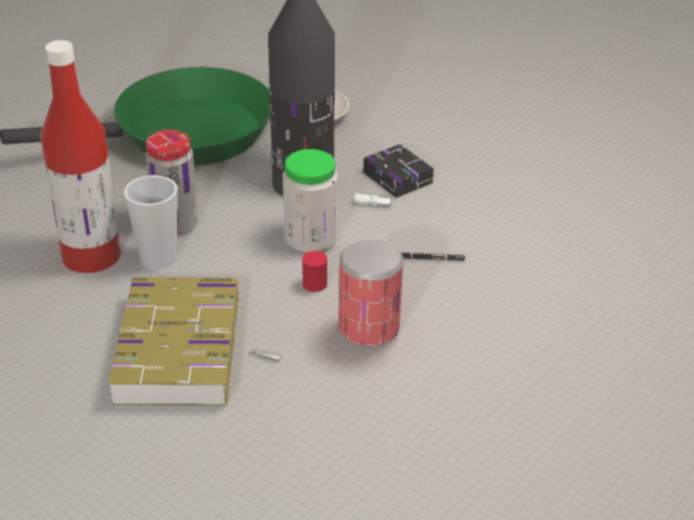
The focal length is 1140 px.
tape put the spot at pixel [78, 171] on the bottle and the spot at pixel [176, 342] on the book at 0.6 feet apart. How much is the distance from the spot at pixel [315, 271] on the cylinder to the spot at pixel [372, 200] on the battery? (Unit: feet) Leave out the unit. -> 0.5
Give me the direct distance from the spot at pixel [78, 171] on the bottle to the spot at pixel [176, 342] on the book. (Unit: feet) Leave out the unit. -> 0.6
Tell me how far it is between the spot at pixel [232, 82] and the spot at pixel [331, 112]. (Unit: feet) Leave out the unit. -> 0.8
